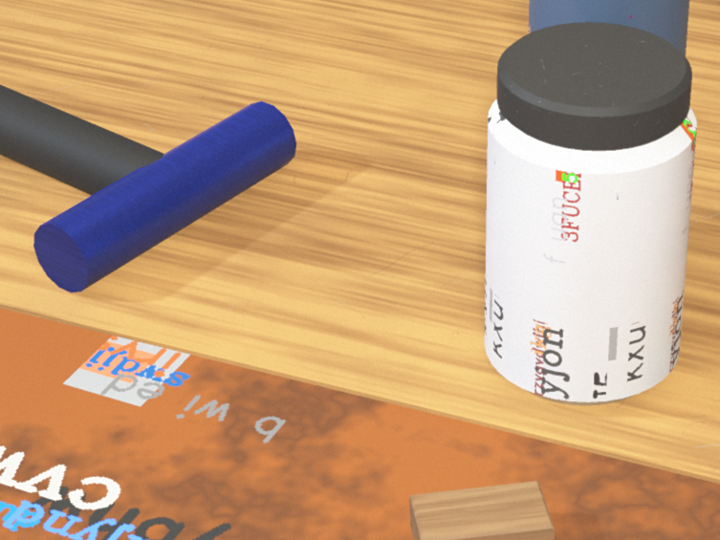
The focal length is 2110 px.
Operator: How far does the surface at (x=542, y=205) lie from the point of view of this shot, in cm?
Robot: 63.8
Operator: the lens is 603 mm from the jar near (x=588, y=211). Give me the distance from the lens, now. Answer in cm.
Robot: 60.3
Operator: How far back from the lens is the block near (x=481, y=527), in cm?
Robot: 58.5
